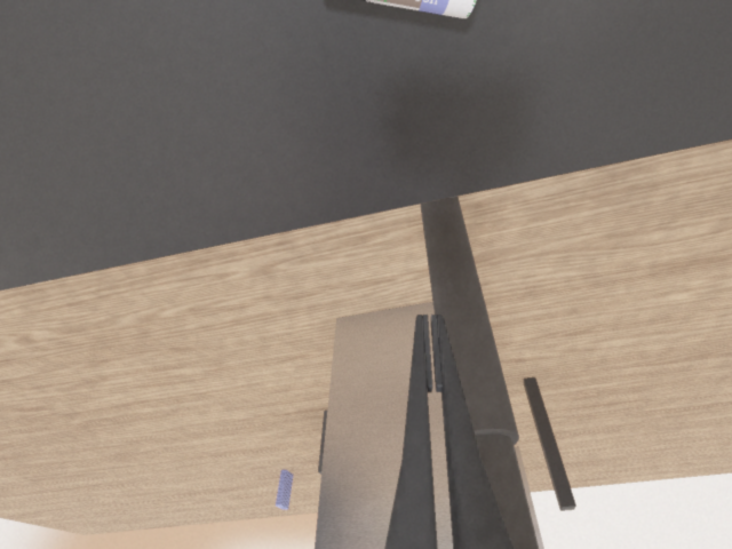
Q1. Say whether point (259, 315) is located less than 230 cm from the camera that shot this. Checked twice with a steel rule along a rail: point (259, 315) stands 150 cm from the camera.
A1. Yes

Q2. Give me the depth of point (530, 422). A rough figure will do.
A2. 226 cm

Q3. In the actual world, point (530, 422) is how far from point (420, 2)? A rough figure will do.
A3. 258 cm

